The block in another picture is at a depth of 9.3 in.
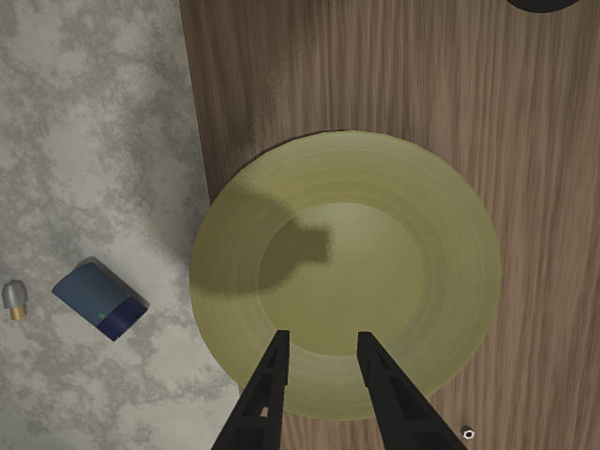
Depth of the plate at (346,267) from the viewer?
8.5 in
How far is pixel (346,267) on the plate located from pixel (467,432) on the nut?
8.5 in
